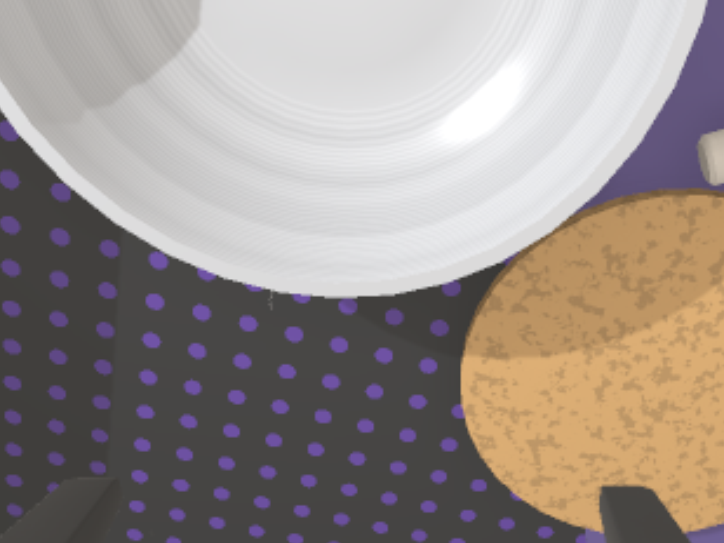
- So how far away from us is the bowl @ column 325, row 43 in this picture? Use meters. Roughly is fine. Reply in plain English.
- I'd estimate 0.14 m.
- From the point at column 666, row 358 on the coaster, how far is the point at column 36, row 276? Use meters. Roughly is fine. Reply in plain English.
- Just about 0.14 m.
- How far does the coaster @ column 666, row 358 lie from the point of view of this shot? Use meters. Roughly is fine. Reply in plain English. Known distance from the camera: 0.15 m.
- Depth: 0.15 m.
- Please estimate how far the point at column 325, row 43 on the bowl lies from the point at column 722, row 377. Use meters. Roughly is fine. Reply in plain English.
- 0.1 m
